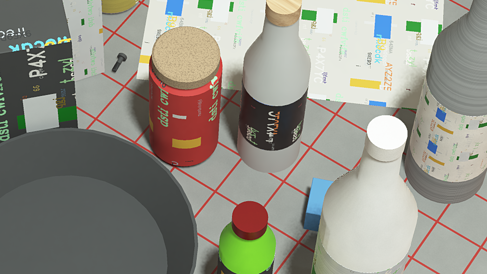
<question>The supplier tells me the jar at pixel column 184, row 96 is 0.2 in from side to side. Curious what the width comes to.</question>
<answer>Roughly 0.2 ft. The 0.2 in figure must have the wrong number or unit.</answer>
